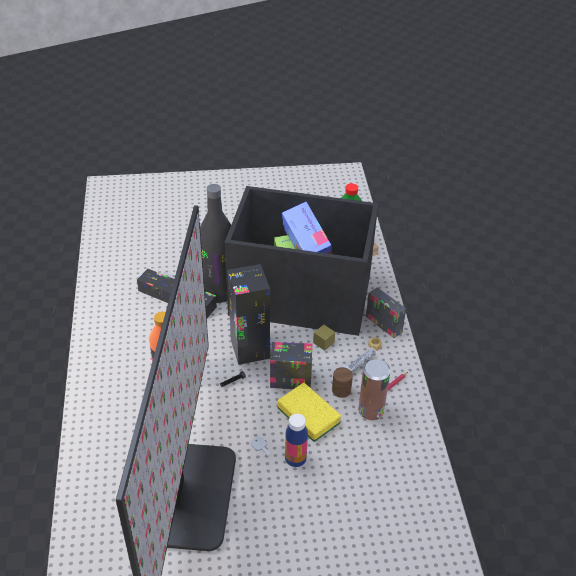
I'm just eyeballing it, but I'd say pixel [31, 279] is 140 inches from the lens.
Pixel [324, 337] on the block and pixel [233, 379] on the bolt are 8.6 inches apart.
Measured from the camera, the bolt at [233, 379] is 69.2 inches away.
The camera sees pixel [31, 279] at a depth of 116 inches.
